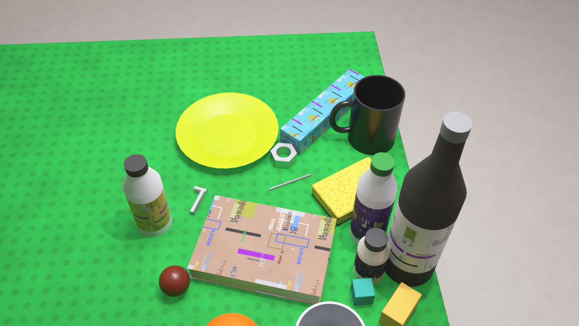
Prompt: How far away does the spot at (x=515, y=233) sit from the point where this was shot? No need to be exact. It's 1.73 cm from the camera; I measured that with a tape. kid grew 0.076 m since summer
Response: 1.73 cm can't be right. It looks like about 1.73 m.

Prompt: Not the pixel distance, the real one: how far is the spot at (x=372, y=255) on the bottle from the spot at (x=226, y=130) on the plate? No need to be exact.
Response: 0.37 m

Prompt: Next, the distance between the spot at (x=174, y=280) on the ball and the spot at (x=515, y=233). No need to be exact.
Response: 1.3 m

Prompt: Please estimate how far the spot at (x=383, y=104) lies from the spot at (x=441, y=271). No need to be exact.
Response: 0.86 m

